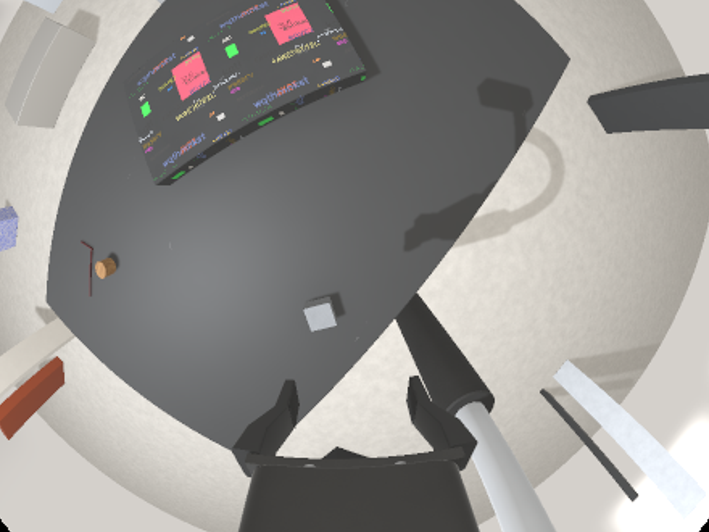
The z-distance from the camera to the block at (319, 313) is 0.287 metres.
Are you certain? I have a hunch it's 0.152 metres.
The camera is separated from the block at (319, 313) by 0.287 metres.
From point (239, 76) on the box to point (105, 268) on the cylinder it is 0.285 metres.
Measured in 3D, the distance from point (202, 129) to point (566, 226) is 1.783 metres.
